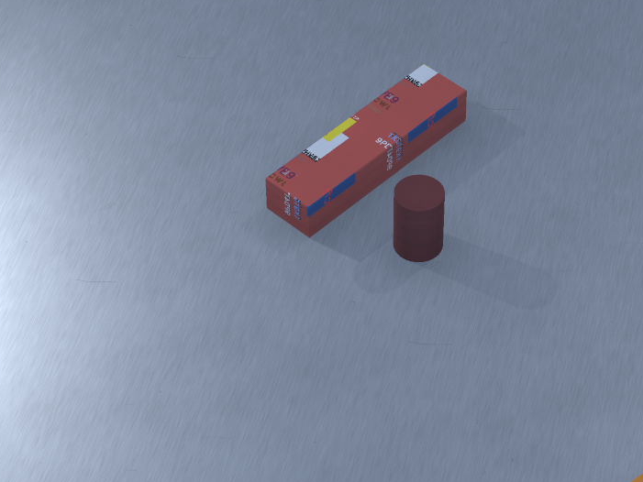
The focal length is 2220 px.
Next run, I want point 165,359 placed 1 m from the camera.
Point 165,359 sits 1.7 m from the camera.
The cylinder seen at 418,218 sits 1.7 m from the camera.
